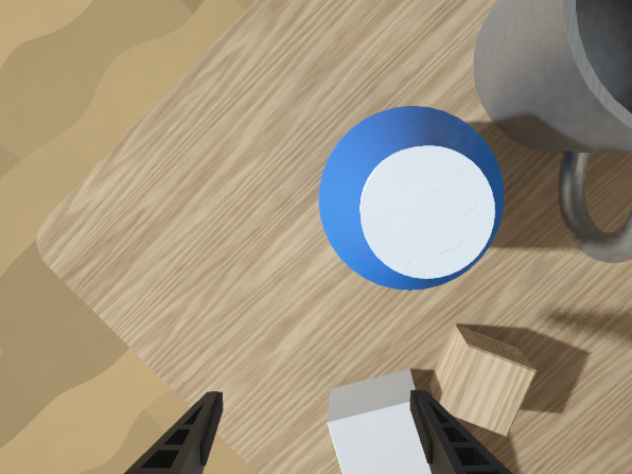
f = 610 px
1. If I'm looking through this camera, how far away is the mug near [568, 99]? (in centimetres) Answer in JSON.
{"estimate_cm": 16.7}
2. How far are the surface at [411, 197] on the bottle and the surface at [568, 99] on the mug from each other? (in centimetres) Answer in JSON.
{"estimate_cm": 6.4}
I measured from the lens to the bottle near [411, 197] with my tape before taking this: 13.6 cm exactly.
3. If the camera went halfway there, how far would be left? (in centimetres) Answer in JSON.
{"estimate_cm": 6.8}
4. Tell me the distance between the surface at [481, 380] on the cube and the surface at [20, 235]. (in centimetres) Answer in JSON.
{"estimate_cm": 21.6}
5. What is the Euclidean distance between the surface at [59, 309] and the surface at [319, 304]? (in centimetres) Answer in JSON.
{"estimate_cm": 12.2}
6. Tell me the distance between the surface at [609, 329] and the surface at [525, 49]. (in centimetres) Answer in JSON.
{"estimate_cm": 14.8}
